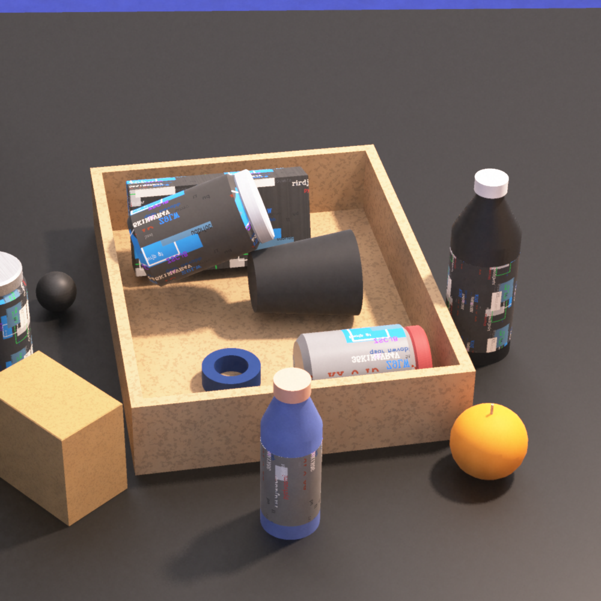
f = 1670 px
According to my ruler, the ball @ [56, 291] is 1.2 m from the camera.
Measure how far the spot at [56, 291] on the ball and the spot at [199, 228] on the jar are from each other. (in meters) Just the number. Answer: 0.12
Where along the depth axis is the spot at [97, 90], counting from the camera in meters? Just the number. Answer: 1.5
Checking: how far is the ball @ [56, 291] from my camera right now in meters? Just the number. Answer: 1.2
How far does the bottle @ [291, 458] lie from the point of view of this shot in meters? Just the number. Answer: 0.99
